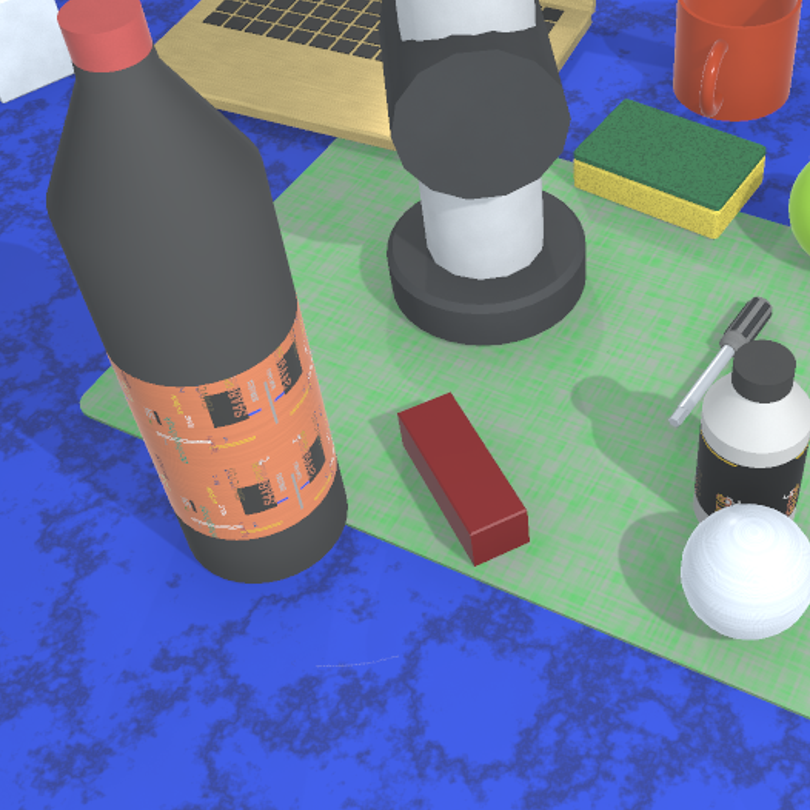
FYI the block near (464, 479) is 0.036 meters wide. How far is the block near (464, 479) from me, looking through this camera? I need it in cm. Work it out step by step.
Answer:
Real size = 3.6 cm (from the question)
Opposite edges: (432, 495), (493, 459)
Size in the image = √((493 − 432)² + (495 − 459)²) = 71 px
Focal length ≈ 1270 px
Distance from the camera = focal length × real size / size in the image = 1270 × 3.6 / 71 = 64.4 cm
